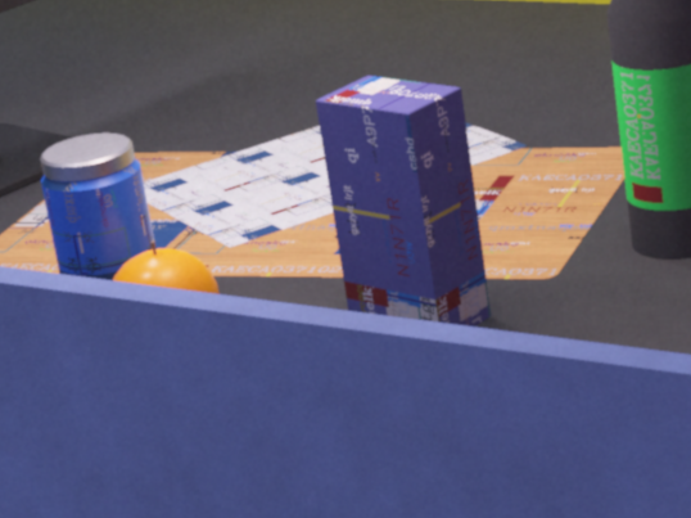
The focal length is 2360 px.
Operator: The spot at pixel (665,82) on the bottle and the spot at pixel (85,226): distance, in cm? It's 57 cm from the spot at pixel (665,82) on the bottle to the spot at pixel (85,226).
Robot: 57
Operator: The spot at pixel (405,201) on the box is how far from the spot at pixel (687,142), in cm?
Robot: 30
